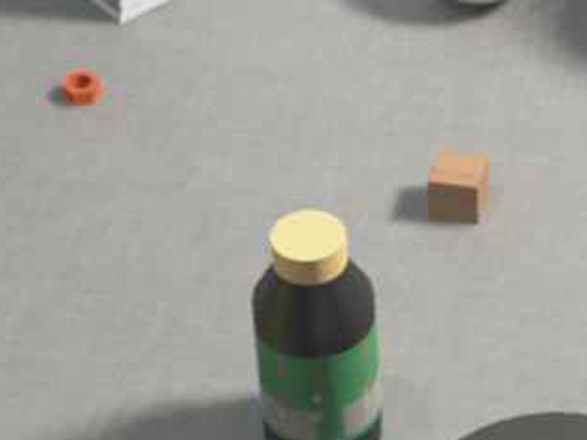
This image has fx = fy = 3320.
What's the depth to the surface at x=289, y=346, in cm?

134

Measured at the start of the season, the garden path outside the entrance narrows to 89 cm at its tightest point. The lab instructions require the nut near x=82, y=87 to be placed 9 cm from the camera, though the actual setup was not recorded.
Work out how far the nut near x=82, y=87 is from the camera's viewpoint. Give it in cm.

158

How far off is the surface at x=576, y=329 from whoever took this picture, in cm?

144

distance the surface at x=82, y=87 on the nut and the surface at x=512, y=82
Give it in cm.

20

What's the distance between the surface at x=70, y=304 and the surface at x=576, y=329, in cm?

22

